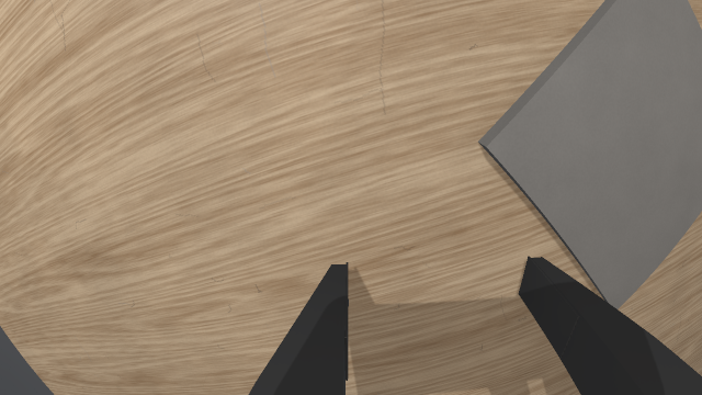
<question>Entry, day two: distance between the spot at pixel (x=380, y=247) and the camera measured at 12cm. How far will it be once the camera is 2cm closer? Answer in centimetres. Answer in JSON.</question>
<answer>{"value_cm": 10}</answer>
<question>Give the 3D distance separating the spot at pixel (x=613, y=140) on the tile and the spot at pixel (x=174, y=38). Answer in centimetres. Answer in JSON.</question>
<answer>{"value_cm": 15.2}</answer>
